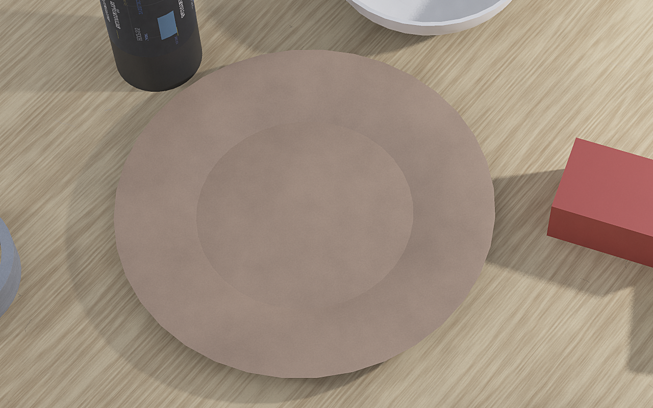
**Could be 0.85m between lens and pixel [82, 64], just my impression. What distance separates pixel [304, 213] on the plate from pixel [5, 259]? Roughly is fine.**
0.19m

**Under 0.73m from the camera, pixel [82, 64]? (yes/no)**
no

